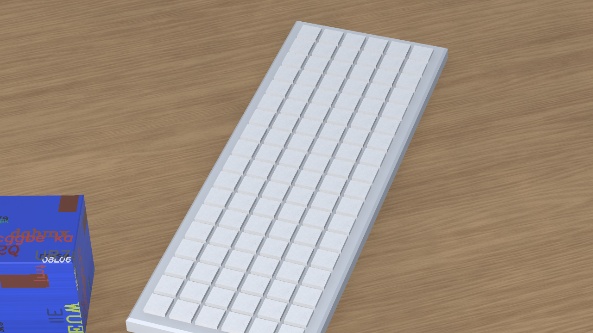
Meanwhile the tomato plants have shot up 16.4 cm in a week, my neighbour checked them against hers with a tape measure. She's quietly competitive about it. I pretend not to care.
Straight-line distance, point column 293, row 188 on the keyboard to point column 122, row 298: 15.3 cm.
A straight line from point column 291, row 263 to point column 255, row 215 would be 6 cm long.
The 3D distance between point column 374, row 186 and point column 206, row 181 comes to 12.4 cm.
